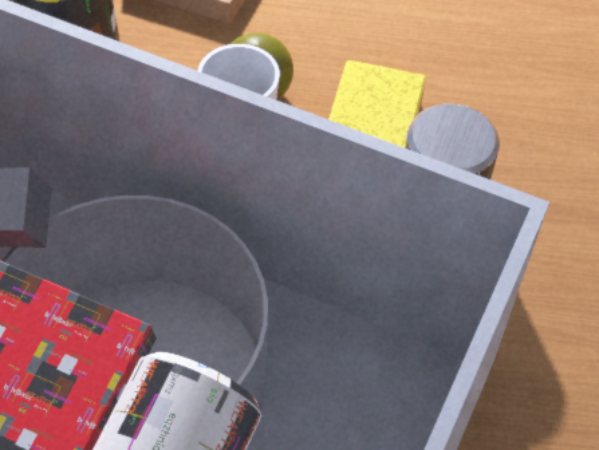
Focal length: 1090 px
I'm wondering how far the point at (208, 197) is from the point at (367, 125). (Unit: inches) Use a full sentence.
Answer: The segment joining the point at (367, 125) and the point at (208, 197) has a length of 7.2 inches.
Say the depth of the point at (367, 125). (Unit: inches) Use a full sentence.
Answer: The distance between the lens and the point at (367, 125) is 38 inches.
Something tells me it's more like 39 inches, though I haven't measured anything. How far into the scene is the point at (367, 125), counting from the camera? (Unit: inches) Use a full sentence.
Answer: The depth at the point at (367, 125) is 38 inches.
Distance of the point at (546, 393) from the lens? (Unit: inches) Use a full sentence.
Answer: The point at (546, 393) has a depth from the camera of 33.9 inches.
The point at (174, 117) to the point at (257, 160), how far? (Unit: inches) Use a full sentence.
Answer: The segment joining the point at (174, 117) and the point at (257, 160) has a length of 2.7 inches.
